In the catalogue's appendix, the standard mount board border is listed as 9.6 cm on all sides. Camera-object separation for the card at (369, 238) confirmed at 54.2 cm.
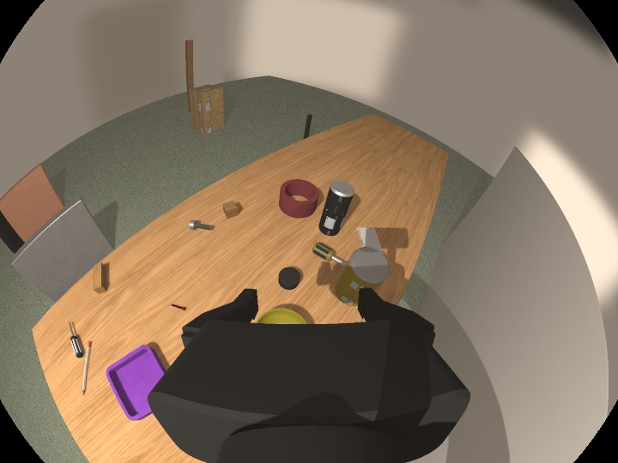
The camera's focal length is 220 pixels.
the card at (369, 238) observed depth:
54.2 cm
